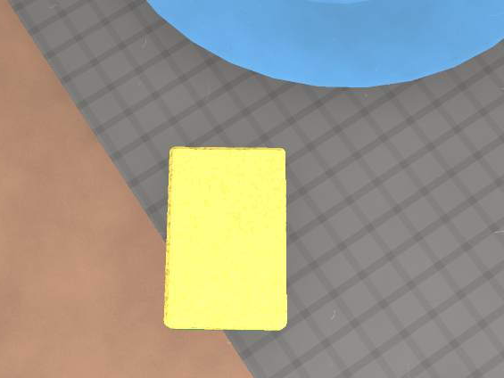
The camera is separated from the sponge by 31.3 cm.
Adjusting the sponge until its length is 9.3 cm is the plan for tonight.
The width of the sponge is 5.6 cm.
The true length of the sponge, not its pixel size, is 8.8 cm.
